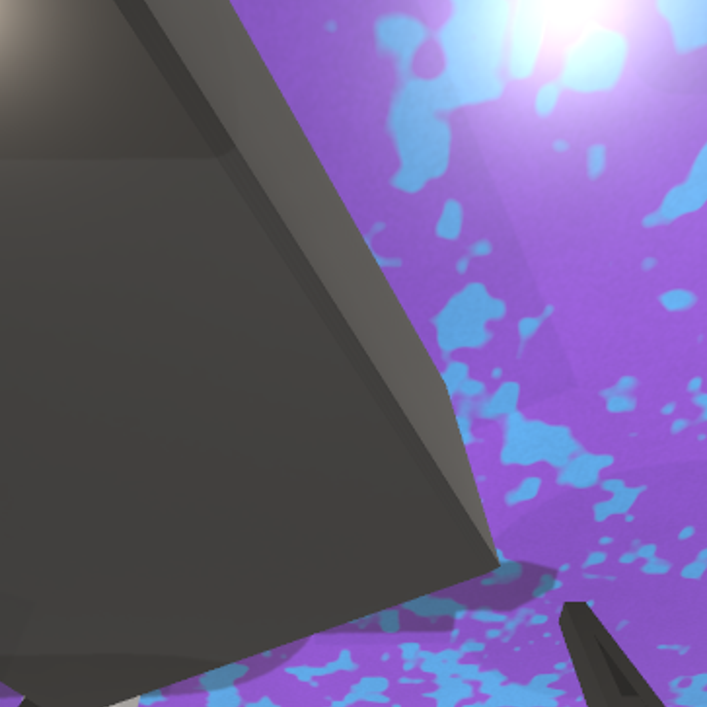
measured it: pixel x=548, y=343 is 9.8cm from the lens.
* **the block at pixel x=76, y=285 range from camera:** 4.7cm.
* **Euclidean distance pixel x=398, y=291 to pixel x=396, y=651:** 9.3cm.
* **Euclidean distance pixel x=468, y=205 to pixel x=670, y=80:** 2.8cm.
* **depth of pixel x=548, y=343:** 9.8cm.
